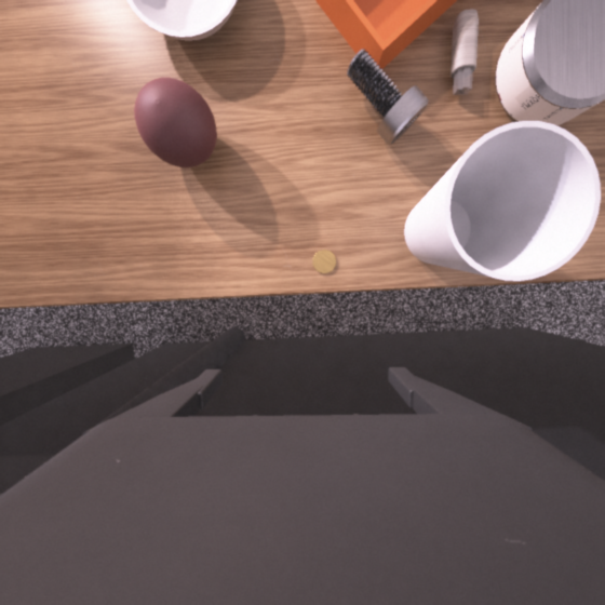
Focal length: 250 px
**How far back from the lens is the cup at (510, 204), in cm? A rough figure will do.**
~19 cm

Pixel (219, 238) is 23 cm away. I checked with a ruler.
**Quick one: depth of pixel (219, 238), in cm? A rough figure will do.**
23 cm

